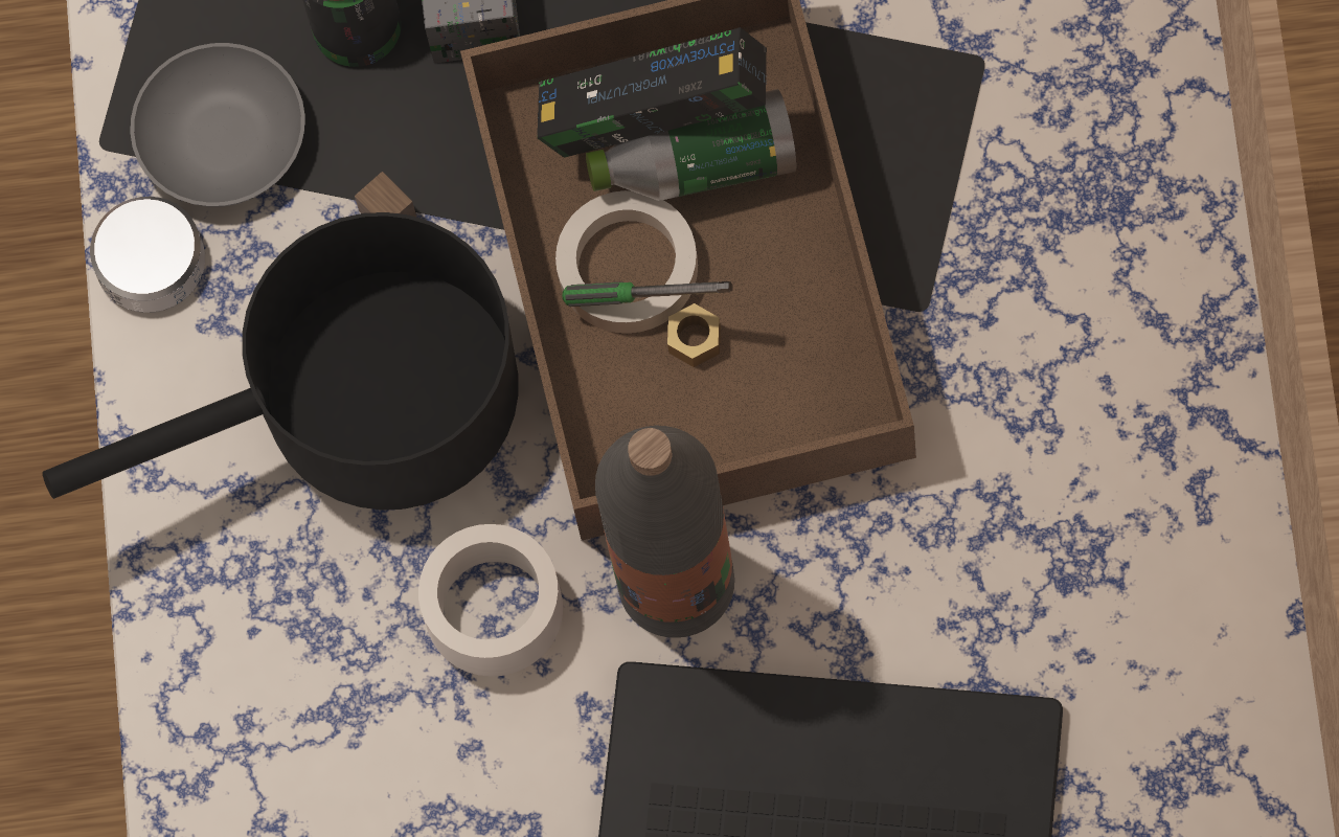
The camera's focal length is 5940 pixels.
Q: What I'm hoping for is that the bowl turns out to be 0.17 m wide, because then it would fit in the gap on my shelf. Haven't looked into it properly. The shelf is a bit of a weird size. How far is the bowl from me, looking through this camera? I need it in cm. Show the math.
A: Real size ≈ 13.3 cm
Edges: (131, 125), (303, 125)
Size in pixels = 303 − 131 = 172 px
Depth = focal length × real size ÷ size in pixels = 5940 × 13.3 ÷ 172 = 459.3 cm
